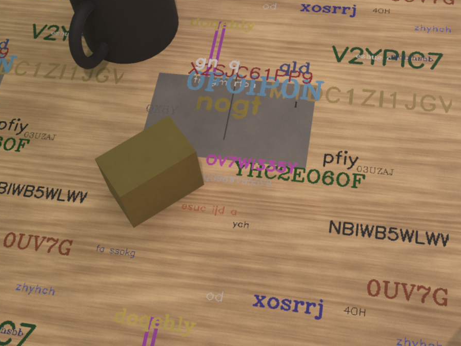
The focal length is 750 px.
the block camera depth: 521 mm
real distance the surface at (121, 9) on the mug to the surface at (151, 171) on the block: 140 mm
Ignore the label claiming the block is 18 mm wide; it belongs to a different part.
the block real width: 65 mm
